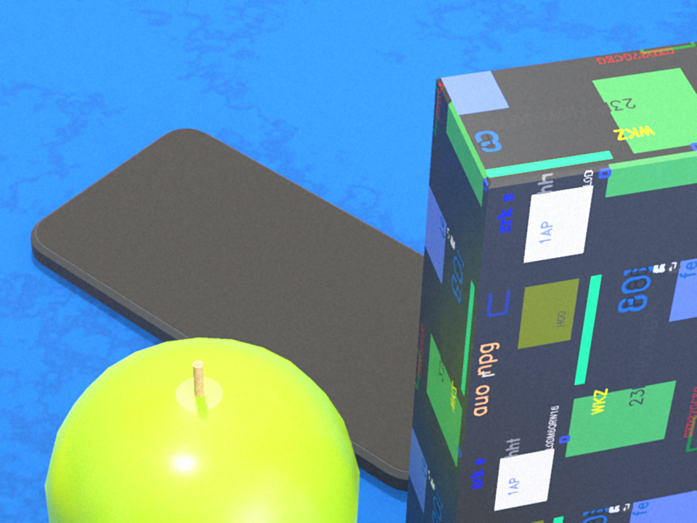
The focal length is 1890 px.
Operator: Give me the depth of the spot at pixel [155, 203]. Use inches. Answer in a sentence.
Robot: The spot at pixel [155, 203] is at a depth of 23.8 inches.
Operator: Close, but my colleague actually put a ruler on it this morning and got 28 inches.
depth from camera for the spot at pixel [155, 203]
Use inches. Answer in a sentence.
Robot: The spot at pixel [155, 203] sits 28 inches from the camera.
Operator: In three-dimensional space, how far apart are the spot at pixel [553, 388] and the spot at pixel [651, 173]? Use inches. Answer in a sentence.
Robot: A string stretched from the spot at pixel [553, 388] to the spot at pixel [651, 173] would measure 2.9 inches.
